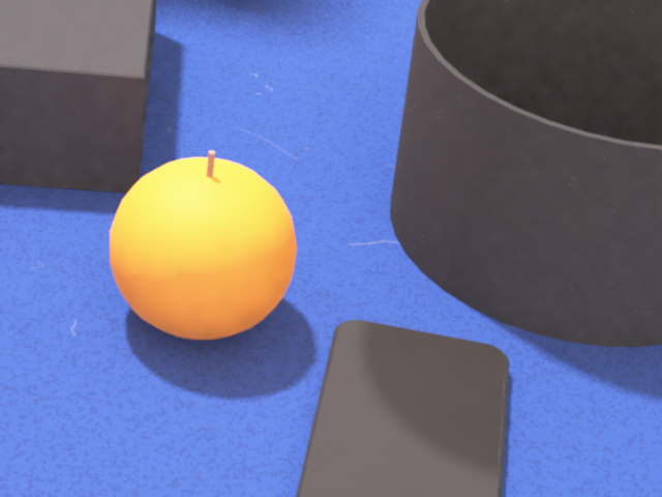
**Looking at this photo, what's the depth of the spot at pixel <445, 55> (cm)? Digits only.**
64.3

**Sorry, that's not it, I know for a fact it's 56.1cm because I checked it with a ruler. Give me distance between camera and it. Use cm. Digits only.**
56.1

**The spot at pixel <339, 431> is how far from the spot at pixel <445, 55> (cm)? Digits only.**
18.9

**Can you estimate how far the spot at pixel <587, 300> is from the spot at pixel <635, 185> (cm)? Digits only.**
4.9

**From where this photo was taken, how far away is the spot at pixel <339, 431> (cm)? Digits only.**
43.4

